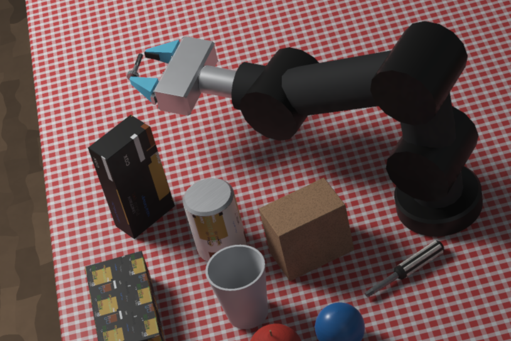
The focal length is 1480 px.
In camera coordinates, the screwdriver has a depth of 2.05 meters.
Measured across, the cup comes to 0.07 meters.
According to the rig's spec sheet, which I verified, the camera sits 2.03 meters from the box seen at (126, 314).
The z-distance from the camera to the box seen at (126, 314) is 2.03 meters.
